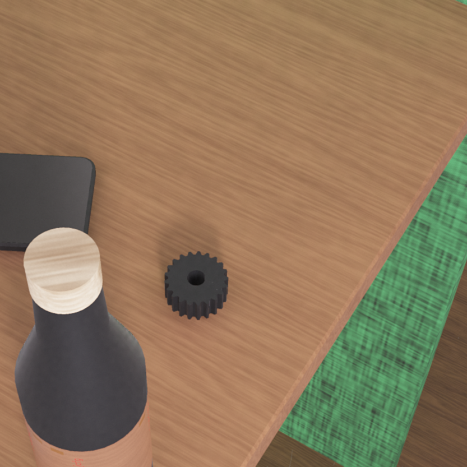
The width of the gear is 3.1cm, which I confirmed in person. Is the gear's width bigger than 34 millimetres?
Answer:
No
